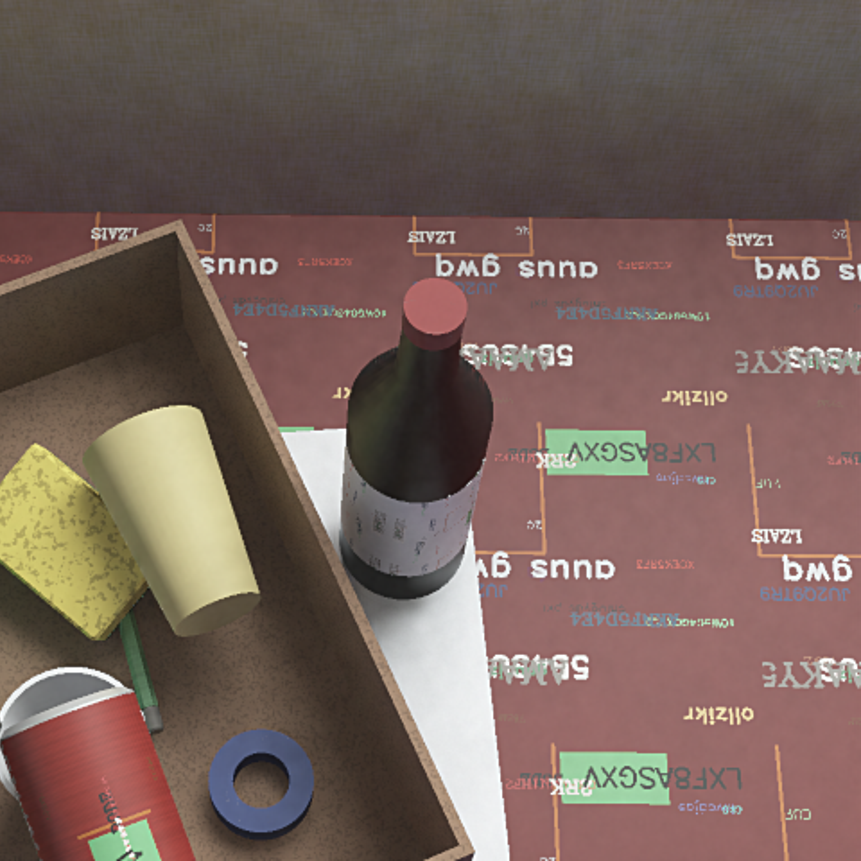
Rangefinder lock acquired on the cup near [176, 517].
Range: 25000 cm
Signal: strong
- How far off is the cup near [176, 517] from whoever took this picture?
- It looks closer to 115.1 cm, so I'd double-check that 25000 cm.
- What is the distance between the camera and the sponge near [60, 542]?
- I'd estimate 121.1 cm.
